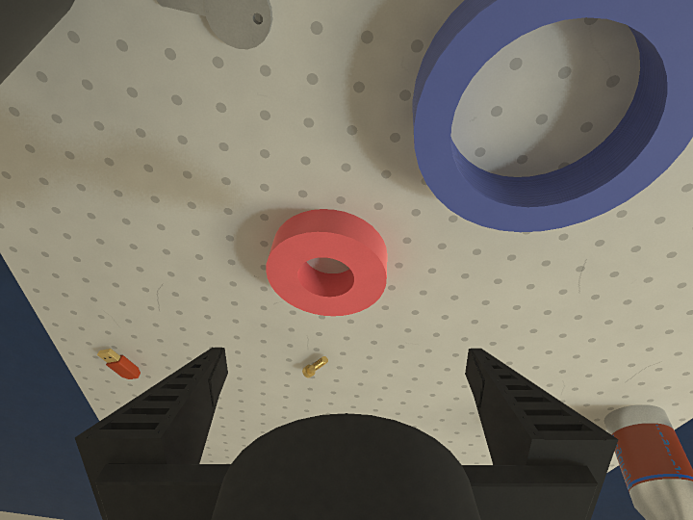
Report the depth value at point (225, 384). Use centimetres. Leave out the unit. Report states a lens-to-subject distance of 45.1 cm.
45.1
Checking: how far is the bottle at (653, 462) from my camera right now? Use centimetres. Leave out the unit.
37.5
